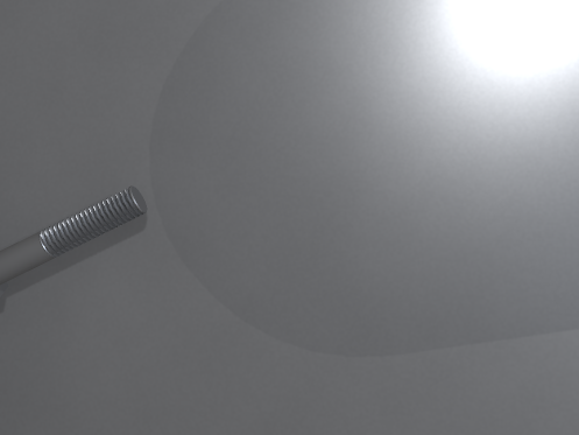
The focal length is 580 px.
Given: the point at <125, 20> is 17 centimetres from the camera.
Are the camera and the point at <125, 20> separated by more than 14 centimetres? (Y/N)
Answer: Y
